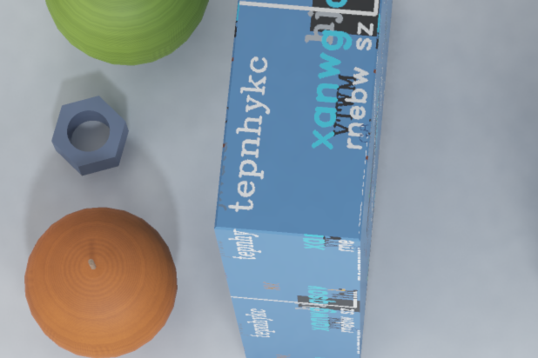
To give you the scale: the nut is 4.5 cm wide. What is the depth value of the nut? 138.7 cm
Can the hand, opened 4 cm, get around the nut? nope
